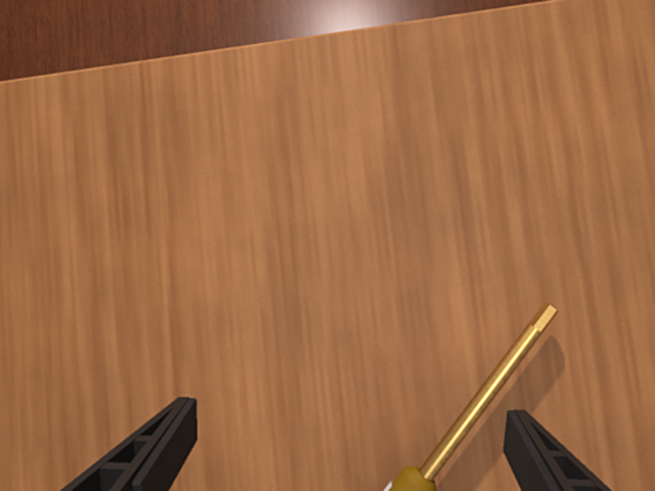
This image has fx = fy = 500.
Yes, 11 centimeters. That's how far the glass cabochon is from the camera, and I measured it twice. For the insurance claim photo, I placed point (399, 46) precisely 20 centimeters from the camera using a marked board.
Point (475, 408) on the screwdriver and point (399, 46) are 14.3 centimeters apart.
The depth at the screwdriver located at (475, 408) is 17.4 centimeters.
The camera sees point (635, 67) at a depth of 18.5 centimeters.
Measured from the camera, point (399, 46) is 20 centimeters away.
